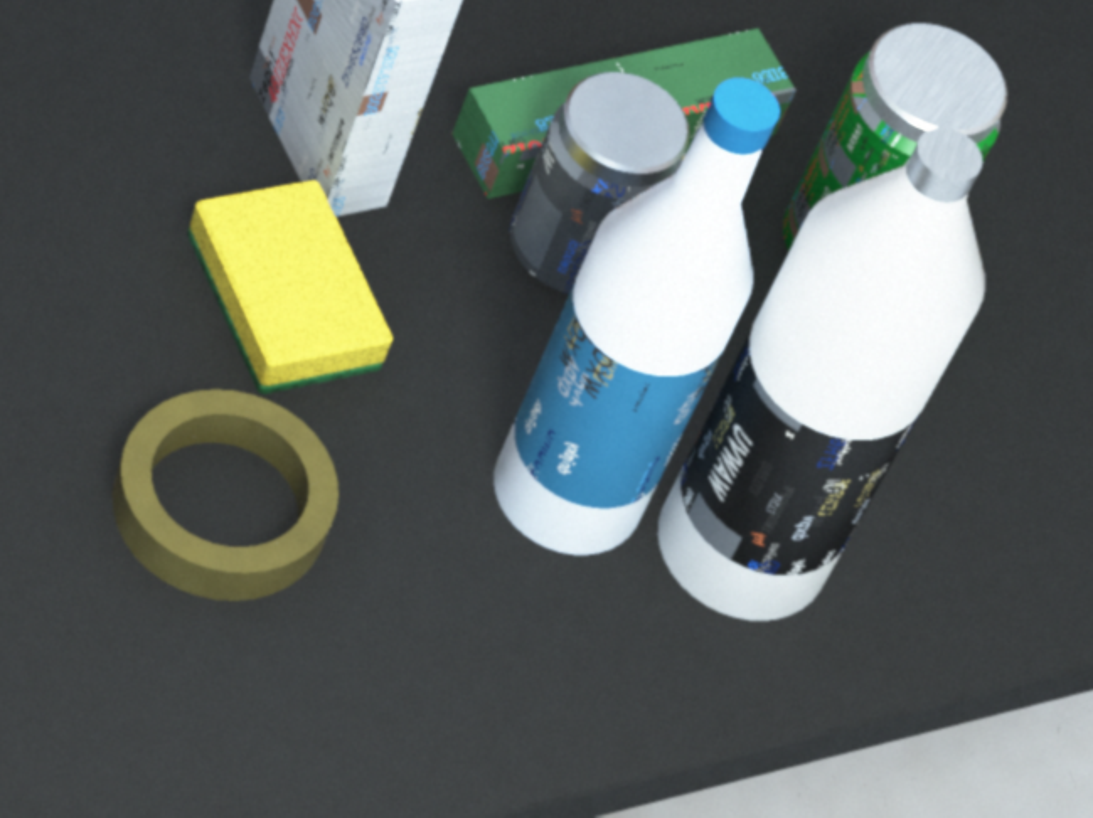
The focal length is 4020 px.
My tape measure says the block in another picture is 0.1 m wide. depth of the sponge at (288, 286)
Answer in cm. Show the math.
Actual size ≈ 7.1 cm
Endpoints: (224, 314), (352, 257)
Size in the image = √((352 - 224)² + (314 - 257)²) = 140 px
Distance from the camera = focal length · actual size / size in the image = 4020 · 7.1 / 140 = 203.9 cm
